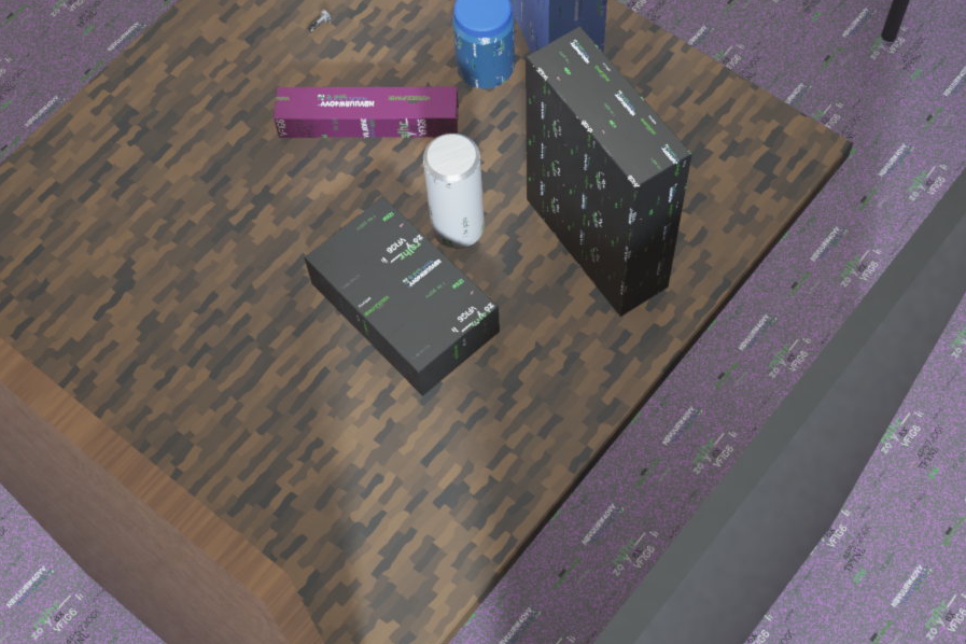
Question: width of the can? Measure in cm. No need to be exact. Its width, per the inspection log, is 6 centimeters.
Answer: 6 centimeters

